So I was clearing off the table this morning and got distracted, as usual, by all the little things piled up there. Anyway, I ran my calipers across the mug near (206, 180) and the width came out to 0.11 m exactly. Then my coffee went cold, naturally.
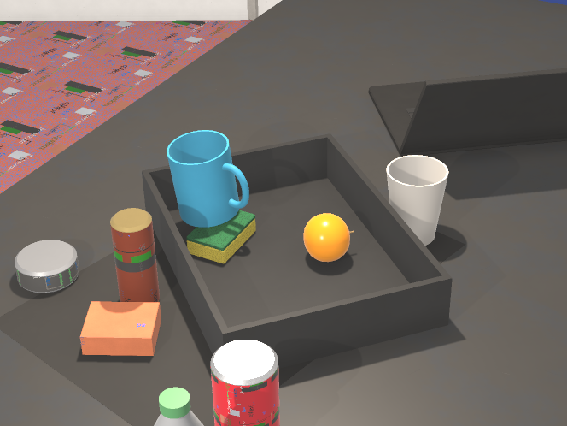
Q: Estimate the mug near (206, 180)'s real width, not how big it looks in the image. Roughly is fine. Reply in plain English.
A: 0.11 m wide.
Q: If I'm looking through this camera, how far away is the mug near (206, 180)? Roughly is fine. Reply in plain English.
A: That's 1.61 m.
